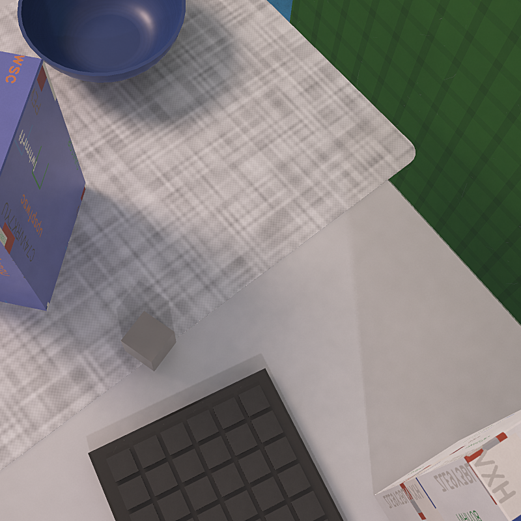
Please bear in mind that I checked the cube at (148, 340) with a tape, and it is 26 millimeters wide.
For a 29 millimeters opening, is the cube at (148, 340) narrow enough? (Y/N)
Y

